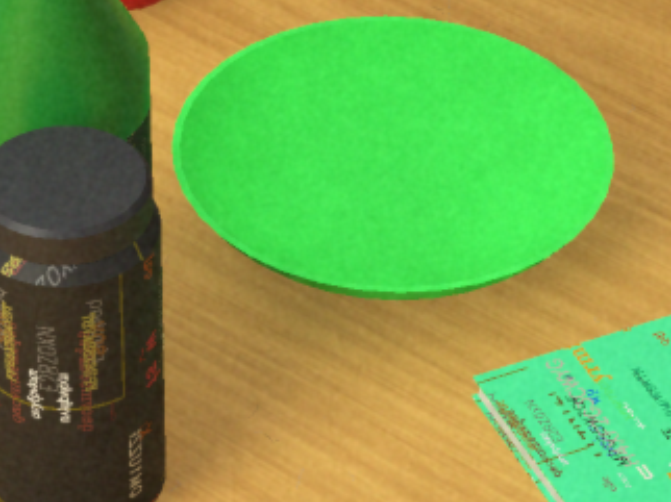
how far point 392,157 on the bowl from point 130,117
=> 206 millimetres
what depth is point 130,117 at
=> 1025 millimetres
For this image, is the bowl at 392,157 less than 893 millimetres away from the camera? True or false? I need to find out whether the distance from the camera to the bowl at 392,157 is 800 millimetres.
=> false
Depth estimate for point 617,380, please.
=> 1104 millimetres
